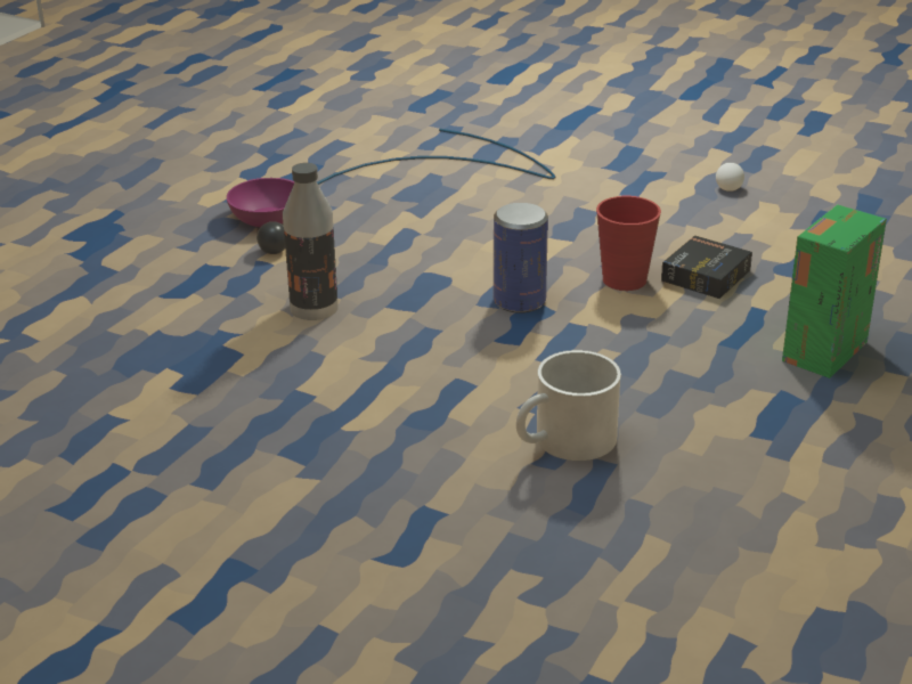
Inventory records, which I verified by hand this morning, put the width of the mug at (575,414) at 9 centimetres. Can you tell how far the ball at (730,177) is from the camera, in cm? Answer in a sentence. The depth is 189 centimetres.
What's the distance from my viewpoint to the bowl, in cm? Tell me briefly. 188 centimetres from the camera.
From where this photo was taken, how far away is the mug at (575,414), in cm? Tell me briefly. Depth: 139 centimetres.
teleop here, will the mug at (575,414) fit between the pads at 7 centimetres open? No
